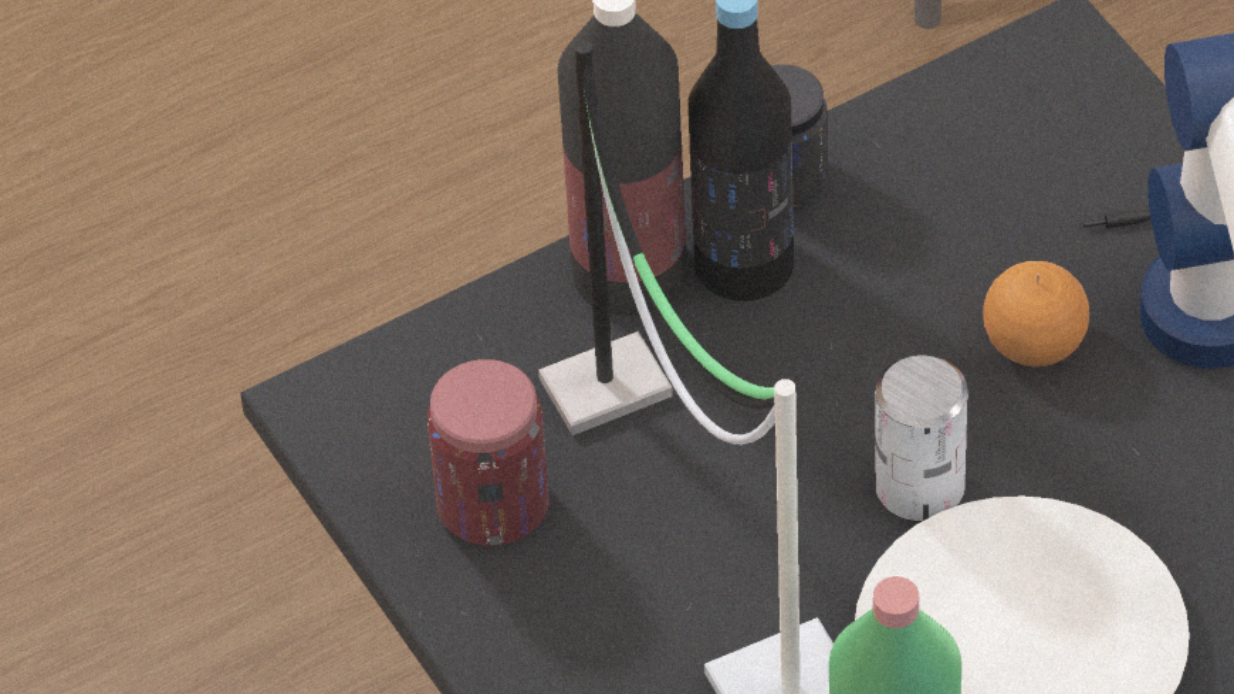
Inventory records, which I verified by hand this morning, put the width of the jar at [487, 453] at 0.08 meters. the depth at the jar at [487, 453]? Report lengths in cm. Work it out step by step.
Real span ≈ 8.0 cm (from the question)
Edges: (432, 457), (545, 447)
Span in the image = √((545 − 432)² + (457 − 447)²) = 113 px
Focal length ≈ 4870 px
Depth = focal length × real span / span in the image = 4870 × 8.0 / 113 = 344.8 cm
